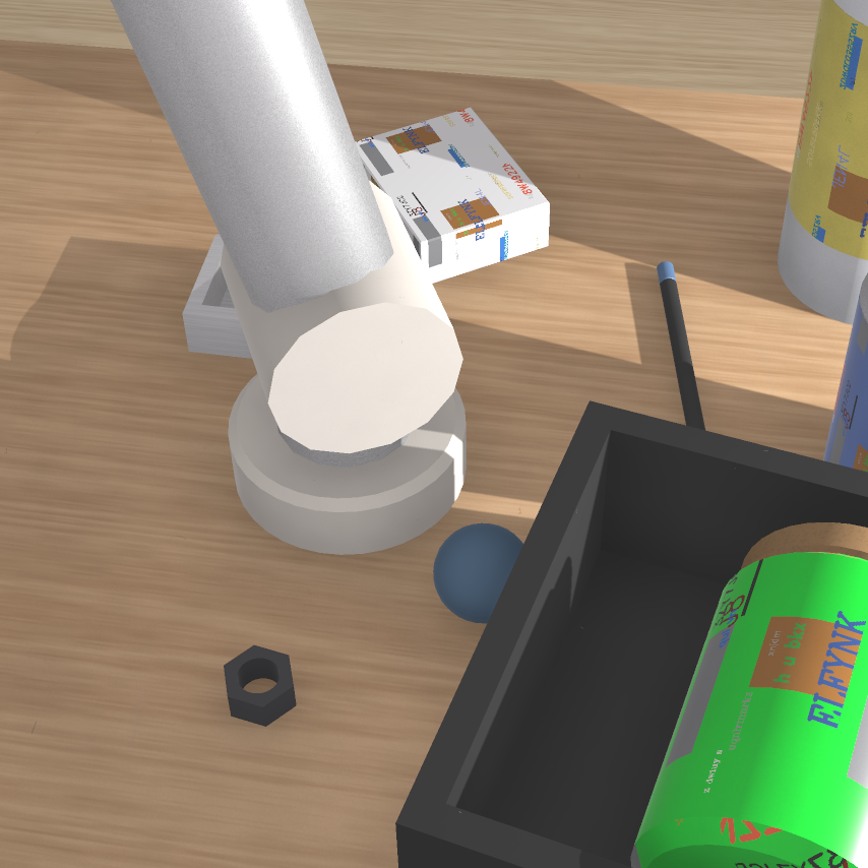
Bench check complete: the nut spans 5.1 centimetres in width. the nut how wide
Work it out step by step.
Actual size ≈ 5.1 cm (your figure)
No estimate is needed, so the answer is 5.1 cm.
